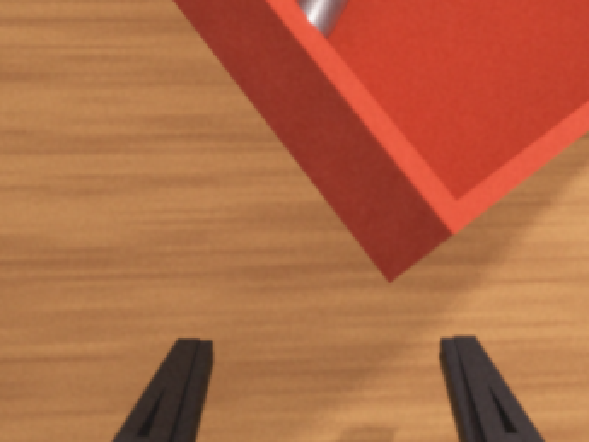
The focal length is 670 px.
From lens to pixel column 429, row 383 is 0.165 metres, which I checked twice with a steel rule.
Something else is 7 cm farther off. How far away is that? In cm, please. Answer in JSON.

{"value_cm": 23.5}

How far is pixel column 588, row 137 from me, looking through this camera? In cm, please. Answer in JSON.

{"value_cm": 18}

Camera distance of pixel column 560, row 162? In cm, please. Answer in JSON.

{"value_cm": 17.8}

